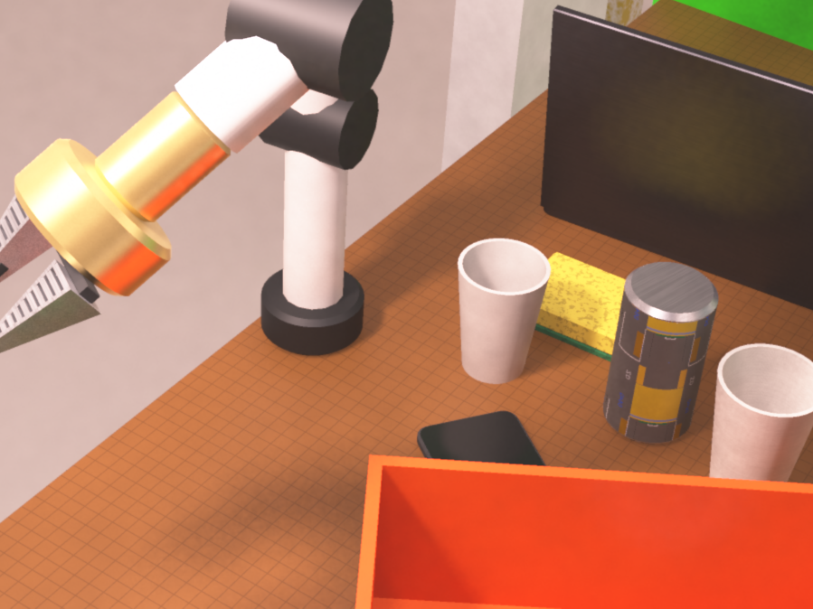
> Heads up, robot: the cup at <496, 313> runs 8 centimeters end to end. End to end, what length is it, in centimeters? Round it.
8 centimeters
